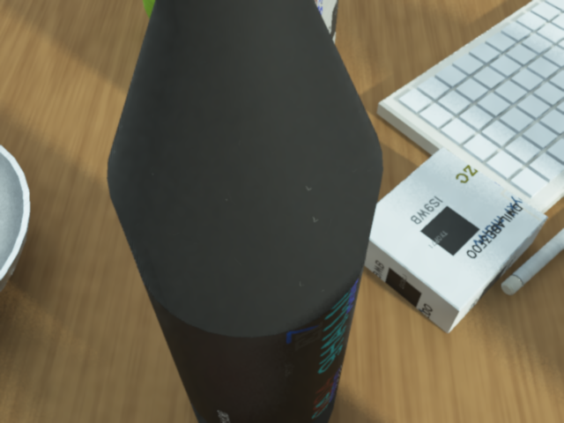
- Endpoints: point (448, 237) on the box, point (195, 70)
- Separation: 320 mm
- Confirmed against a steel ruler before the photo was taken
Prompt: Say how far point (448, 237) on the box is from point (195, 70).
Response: 320 mm

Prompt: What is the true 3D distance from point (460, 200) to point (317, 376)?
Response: about 223 mm

